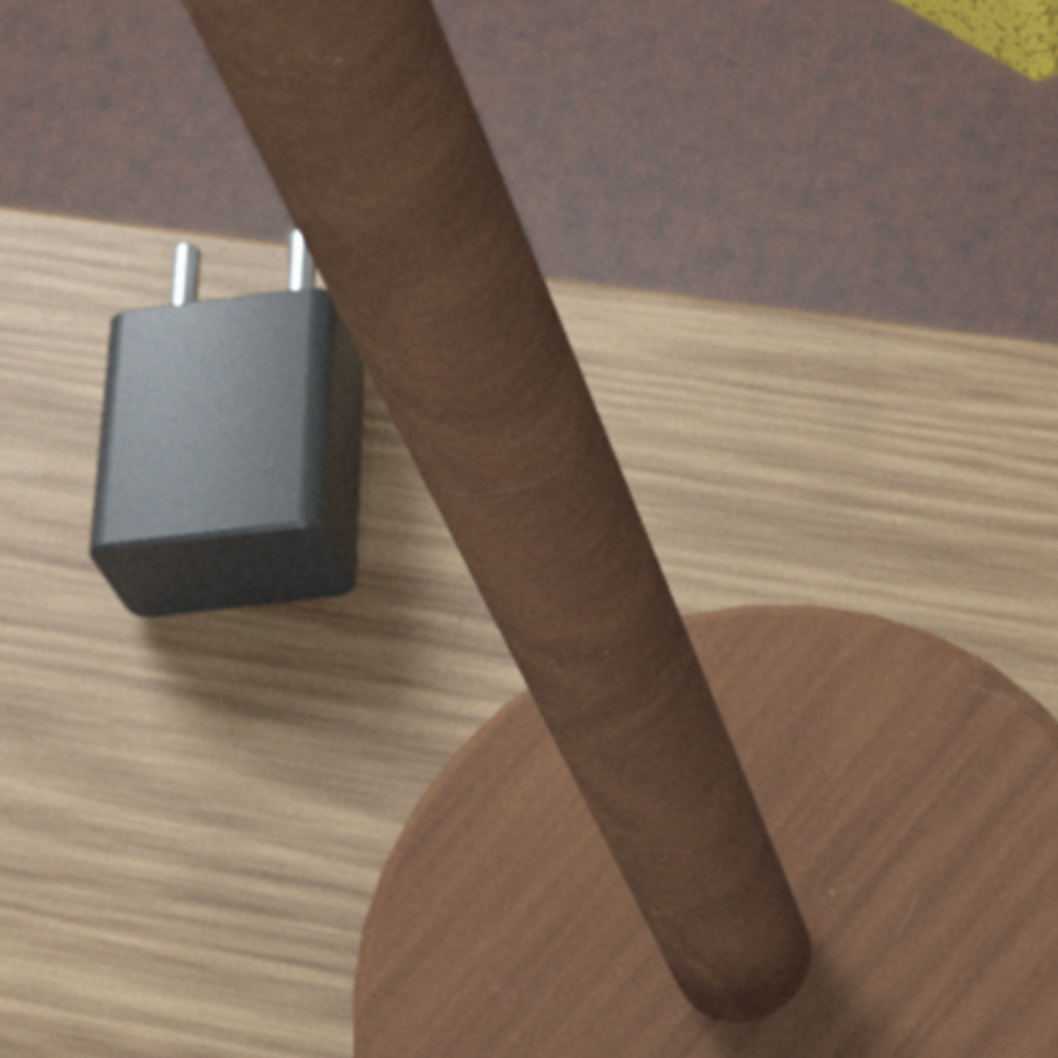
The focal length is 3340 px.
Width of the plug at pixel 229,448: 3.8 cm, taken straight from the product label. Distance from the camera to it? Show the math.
Real span = 3.8 cm (your figure)
Edges: (103, 419), (361, 430)
Span in the image = √((361 − 103)² + (430 − 419)²) = 258 px
Depth = focal length × real span ÷ span in the image = 3340 × 3.8 ÷ 258 = 49.2 cm
